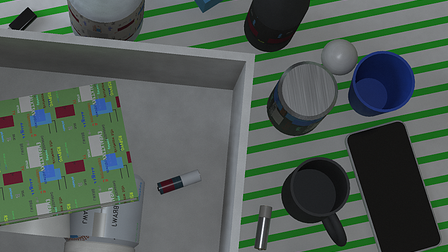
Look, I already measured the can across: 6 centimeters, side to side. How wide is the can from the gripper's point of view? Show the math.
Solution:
Physical span ~ 6.0 cm (given)
No estimate is needed, so the answer is 6.0 cm.
